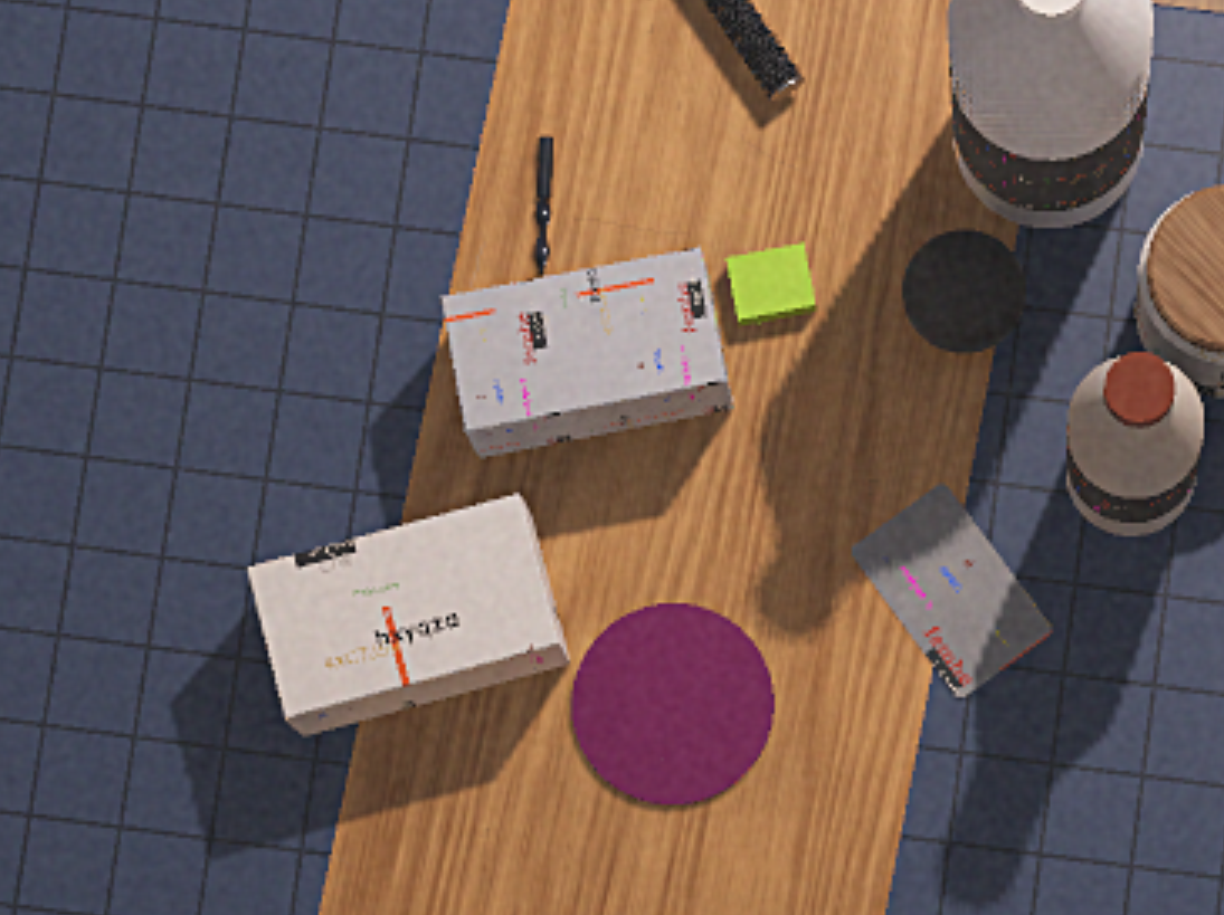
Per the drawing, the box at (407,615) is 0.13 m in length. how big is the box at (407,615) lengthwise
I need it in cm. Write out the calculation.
Real size ~ 13.0 cm, as given
No estimate is needed, so the answer is 13.0 cm.
